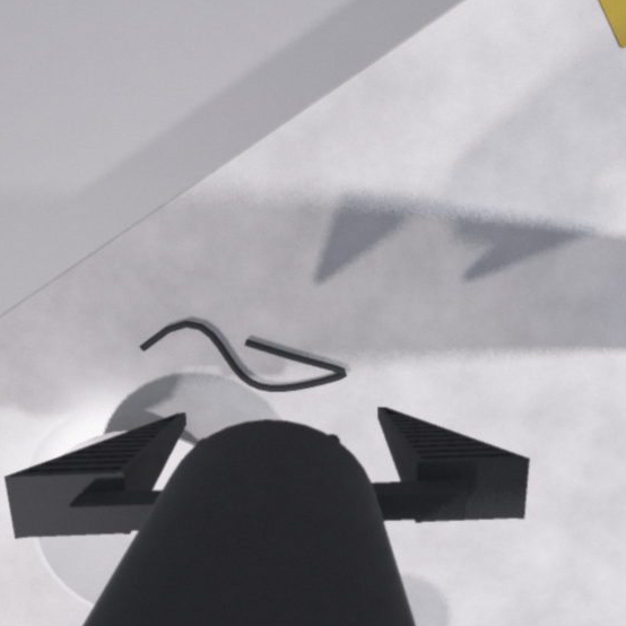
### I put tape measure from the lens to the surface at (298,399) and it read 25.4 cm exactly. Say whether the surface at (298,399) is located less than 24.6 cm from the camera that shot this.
No.

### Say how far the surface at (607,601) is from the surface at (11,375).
48.2 cm.

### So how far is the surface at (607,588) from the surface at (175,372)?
37.5 cm.

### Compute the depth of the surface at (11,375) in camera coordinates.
24.7 cm.

